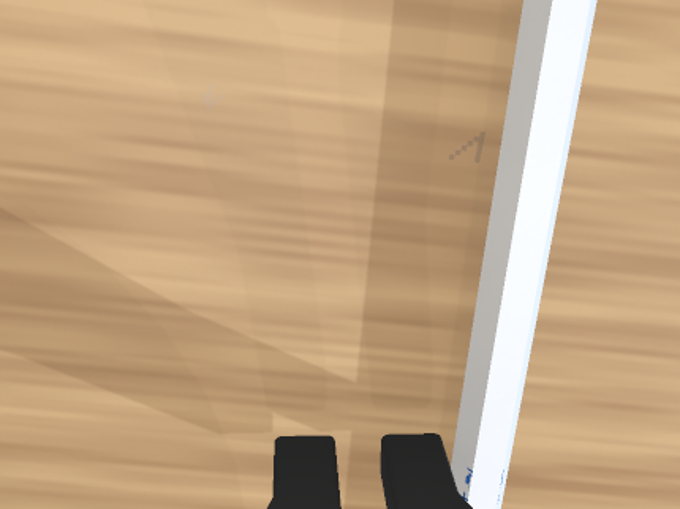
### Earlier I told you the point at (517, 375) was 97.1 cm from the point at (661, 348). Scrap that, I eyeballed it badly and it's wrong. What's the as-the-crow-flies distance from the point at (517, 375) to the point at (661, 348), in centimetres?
The distance is about 2.8 cm.

